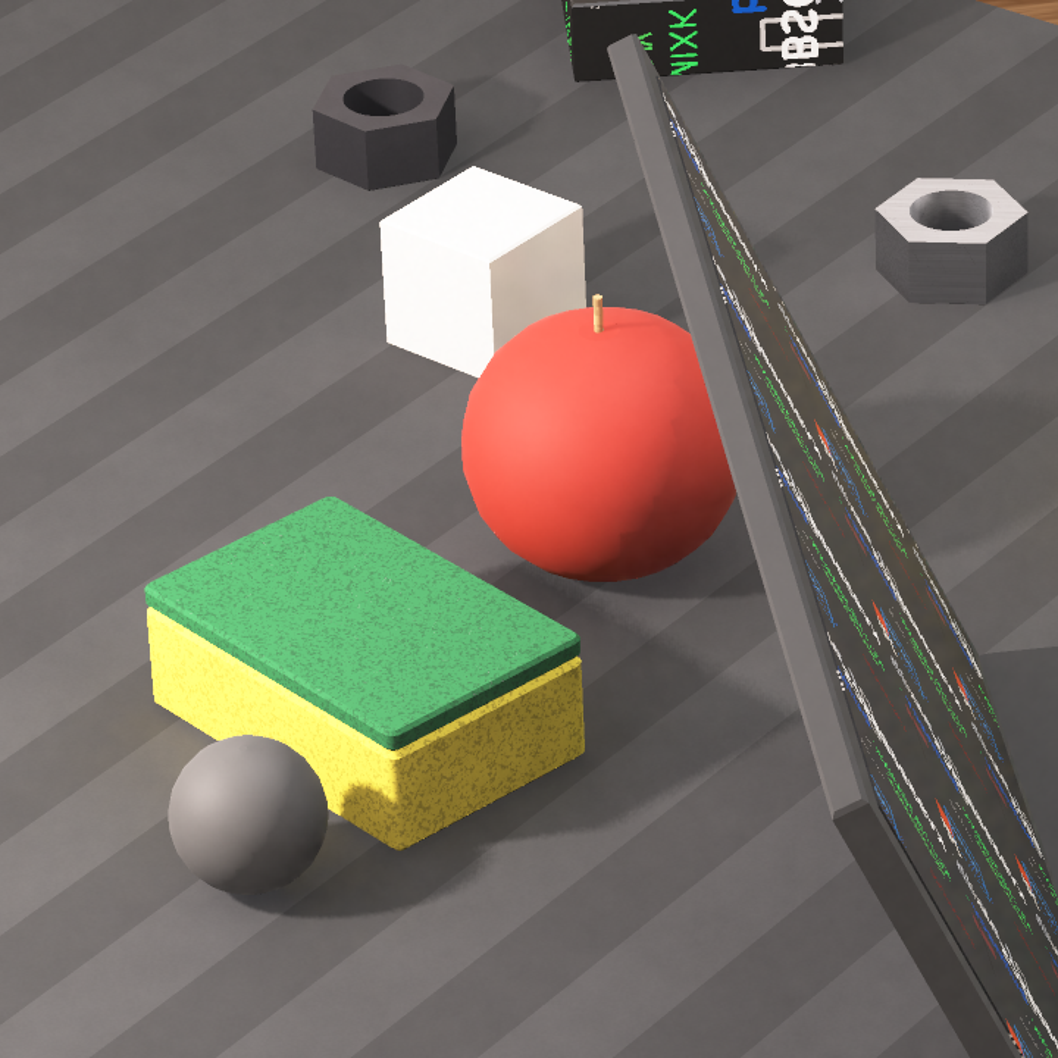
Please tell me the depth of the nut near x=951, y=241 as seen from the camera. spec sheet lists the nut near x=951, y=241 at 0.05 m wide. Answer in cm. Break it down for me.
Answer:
Actual size = 5.0 cm (as stated)
Opposite edges: (876, 240), (1026, 240)
Apparent size = 1026 − 876 = 150 px
Focal length ≈ 6140 px
Depth = focal length × actual size / apparent size = 6140 × 5.0 / 150 = 204.7 cm
